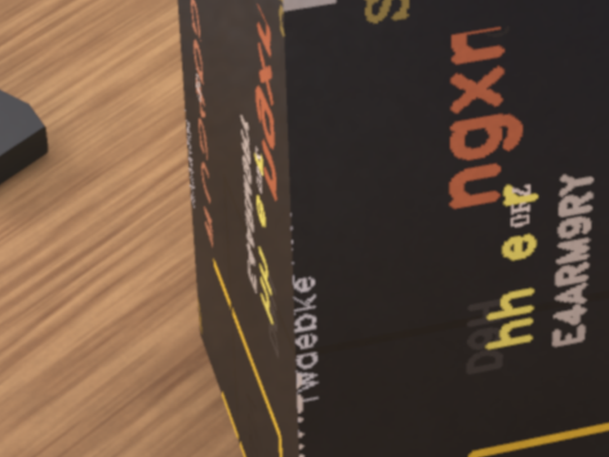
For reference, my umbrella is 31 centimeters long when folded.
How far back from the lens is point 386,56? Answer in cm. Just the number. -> 27.5
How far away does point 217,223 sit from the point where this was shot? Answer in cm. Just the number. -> 34
